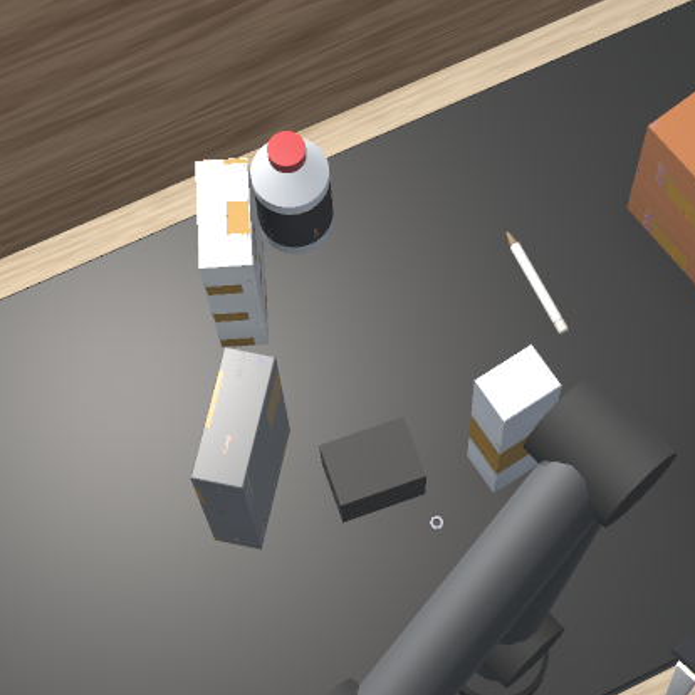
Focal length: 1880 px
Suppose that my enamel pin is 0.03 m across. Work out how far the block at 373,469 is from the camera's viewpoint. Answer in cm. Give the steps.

Physical span ≈ 7.2 cm
Opposite edges: (329, 484), (417, 453)
Span in pixels = √((417 − 329)² + (484 − 453)²) = 93 px
Depth = focal length × physical span / span in pixels = 1880 × 7.2 / 93 = 145.5 cm
